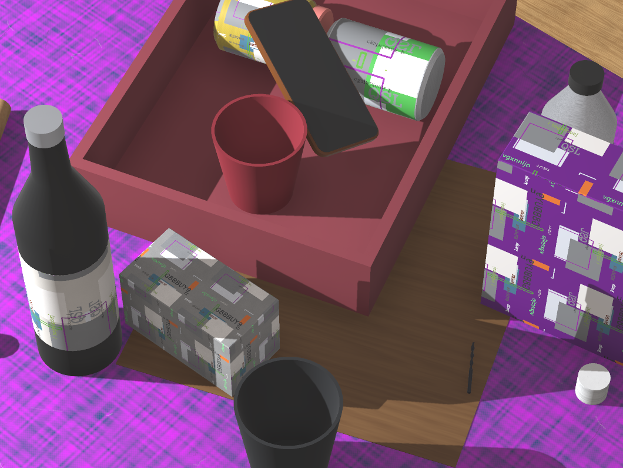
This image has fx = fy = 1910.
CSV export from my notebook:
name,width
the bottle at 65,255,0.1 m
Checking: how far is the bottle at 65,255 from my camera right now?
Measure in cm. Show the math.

Real span = 10.0 cm (as stated)
Edge pixels: (18, 249), (107, 231)
Span in the image = sqrt((107 - 18)^2 + (249 - 231)^2) = 91 px
Depth = focal length * real span / span in the image = 1910 * 10.0 / 91 = 209.9 cm
